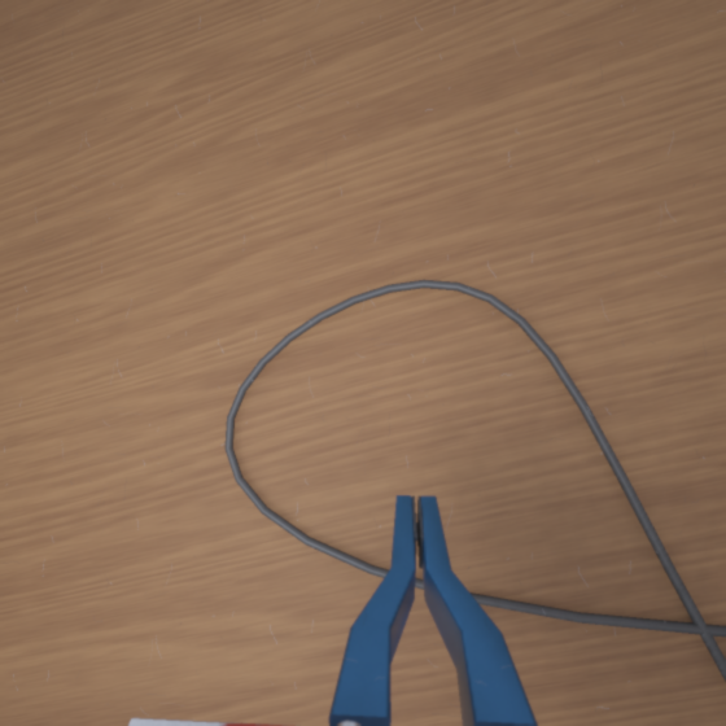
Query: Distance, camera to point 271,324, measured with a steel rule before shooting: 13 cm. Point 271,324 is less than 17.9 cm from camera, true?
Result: yes
